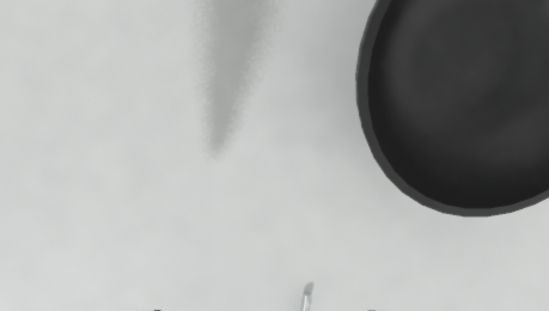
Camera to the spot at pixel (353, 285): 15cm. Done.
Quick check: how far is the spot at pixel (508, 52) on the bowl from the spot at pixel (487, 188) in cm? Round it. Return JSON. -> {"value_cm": 4}
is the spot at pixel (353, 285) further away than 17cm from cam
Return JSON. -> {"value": false}
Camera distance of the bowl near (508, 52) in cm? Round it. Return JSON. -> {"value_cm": 13}
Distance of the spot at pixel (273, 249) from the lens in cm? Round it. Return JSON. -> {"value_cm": 14}
